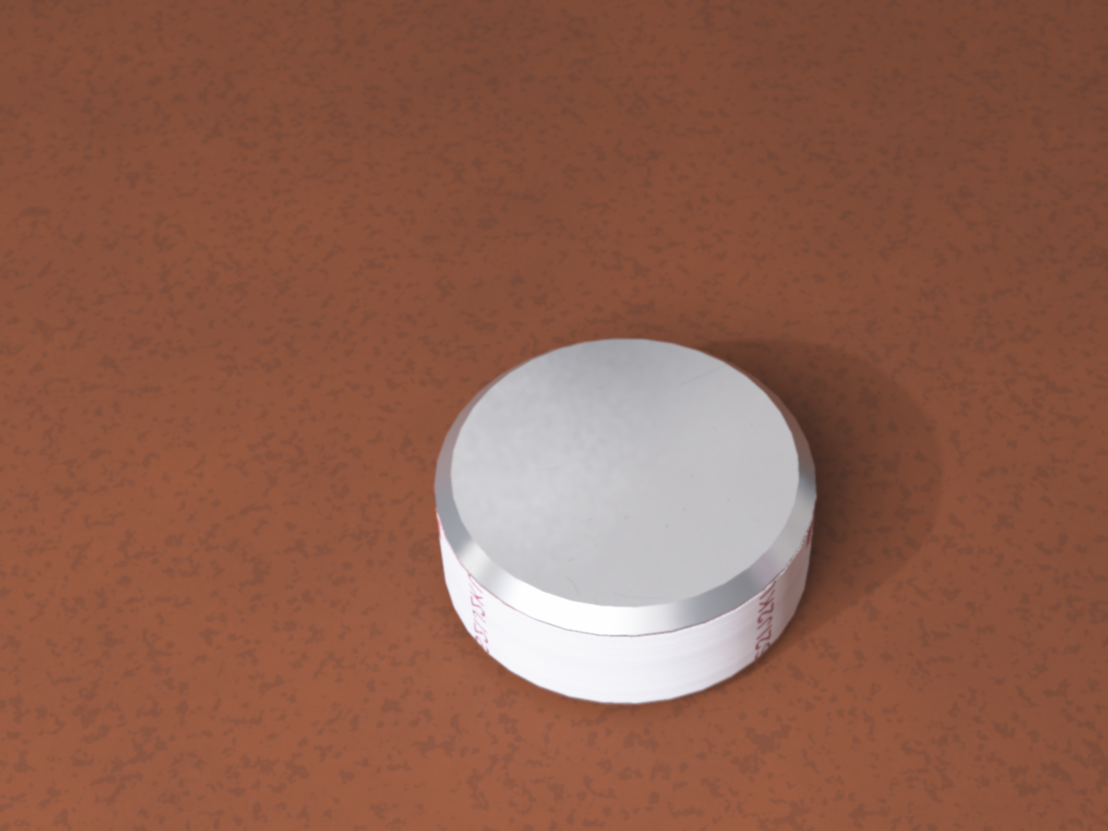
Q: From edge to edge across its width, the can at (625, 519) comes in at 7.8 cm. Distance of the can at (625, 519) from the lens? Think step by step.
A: Physical span = 7.8 cm (given)
Edges: (438, 521), (812, 521)
Span in pixels = 812 - 438 = 374 px
Focal length ≈ 1850 px
Distance = focal length * physical span / span in pixels = 1850 * 7.8 / 374 = 38.6 cm
